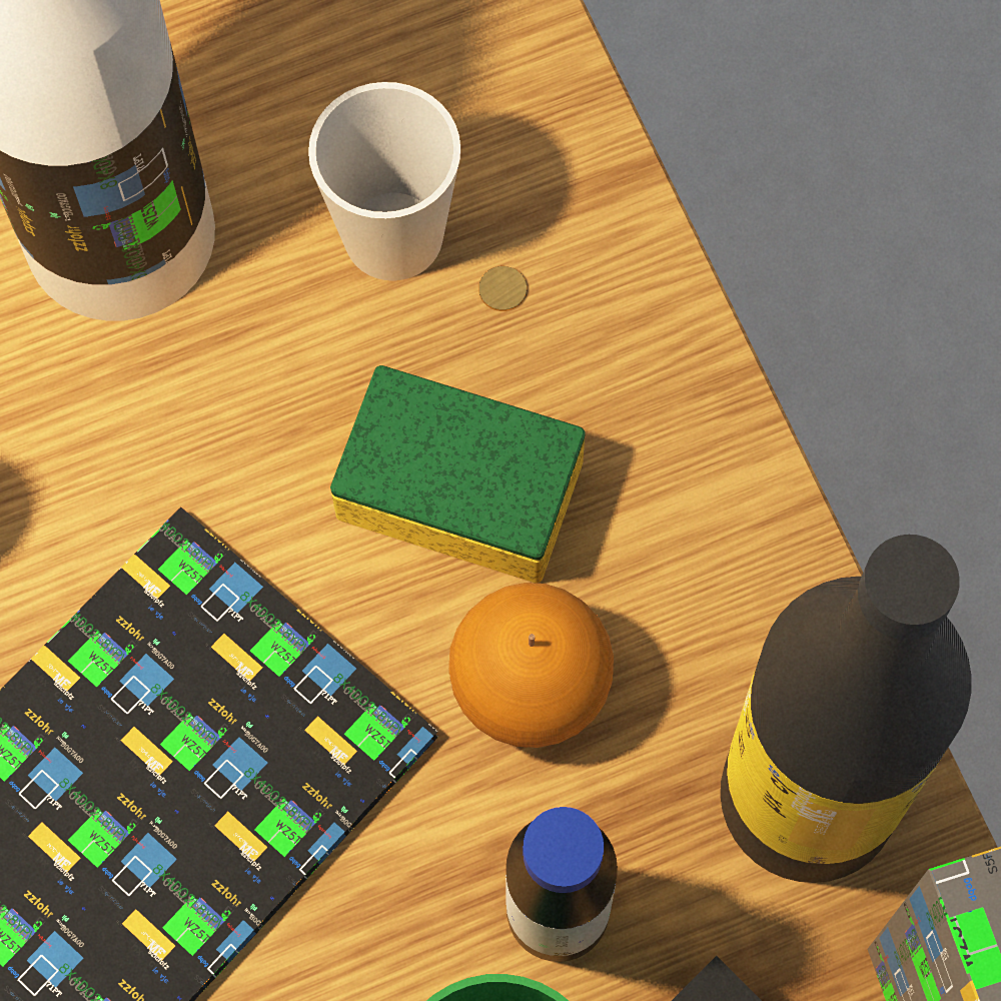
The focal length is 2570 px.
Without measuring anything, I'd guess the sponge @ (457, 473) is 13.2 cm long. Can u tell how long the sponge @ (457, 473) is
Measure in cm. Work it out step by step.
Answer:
Distance: about 110.8 cm
Edge pixels: (348, 438), (567, 507)
Apparent size = sqrt((567 - 348)^2 + (507 - 438)^2) = 230 px
Real size = distance * apparent size / focal length = 110.8 * 230 / 2570 = 9.9 cm
